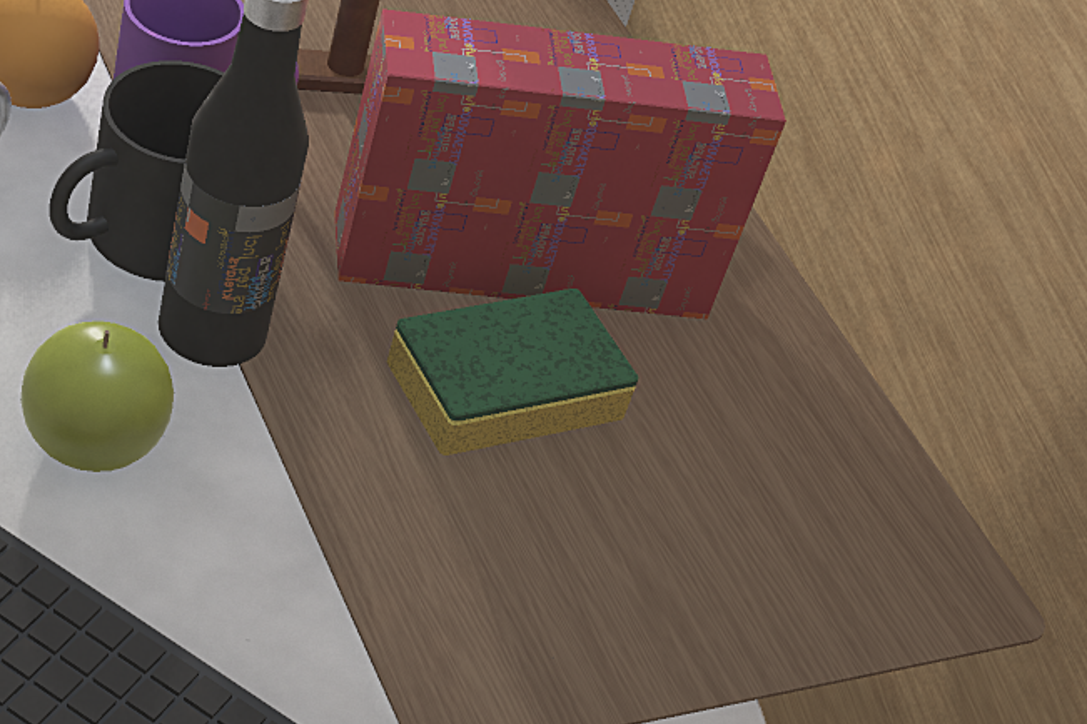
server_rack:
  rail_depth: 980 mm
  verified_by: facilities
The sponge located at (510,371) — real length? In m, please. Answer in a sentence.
Along its longest axis, the sponge located at (510,371) measures 0.119 m.
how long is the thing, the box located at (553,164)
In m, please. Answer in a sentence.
Along its longest axis, the box located at (553,164) measures 0.223 m.
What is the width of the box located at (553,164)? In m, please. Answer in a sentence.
The true width of the box located at (553,164) is 0.152 m.
